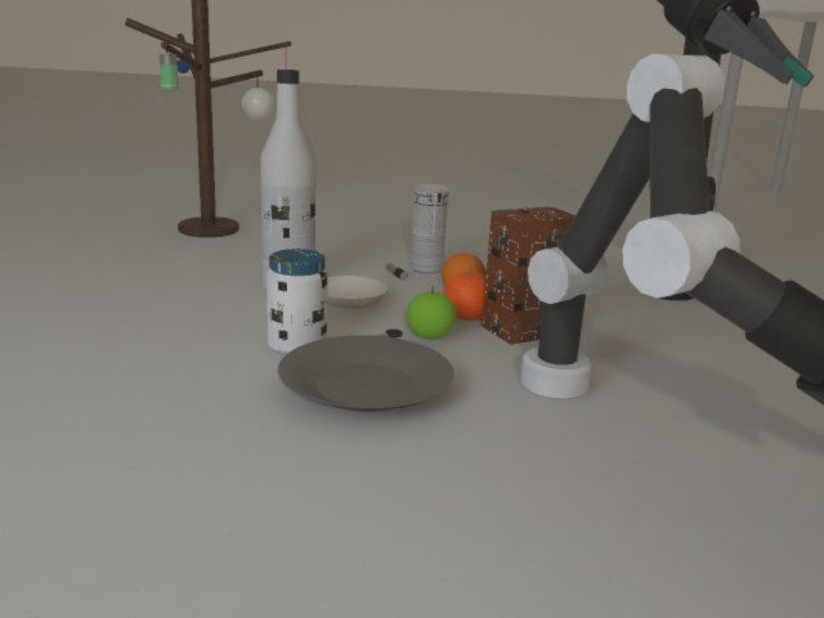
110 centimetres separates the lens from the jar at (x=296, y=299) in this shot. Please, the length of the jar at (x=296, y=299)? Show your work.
Distance ~ 110.0 cm (your figure)
Edges: (296, 249), (296, 346)
Apparent size = 346 - 249 = 97 px
Focal length ~ 770 px
Physical size = distance * apparent size / focal length = 110.0 * 97 / 770 = 13.9 cm
